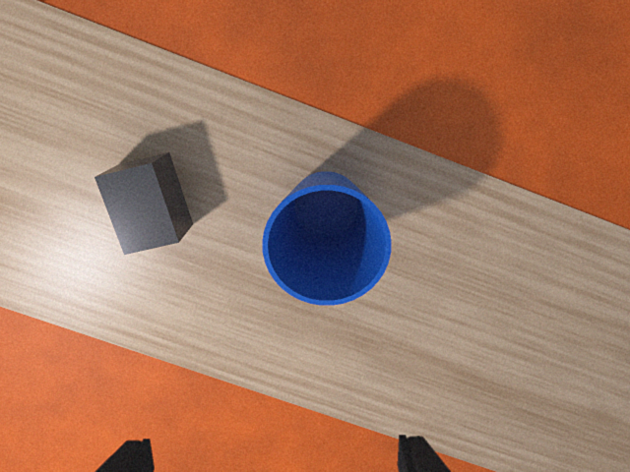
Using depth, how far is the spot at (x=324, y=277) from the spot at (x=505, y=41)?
18.1 cm.
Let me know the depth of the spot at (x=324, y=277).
30.5 cm.
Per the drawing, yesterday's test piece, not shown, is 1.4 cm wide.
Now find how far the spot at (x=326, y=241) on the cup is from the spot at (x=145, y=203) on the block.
11.9 cm.
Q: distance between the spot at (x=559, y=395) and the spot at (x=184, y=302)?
29.2 cm.
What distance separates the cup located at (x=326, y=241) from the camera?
34.7 cm.
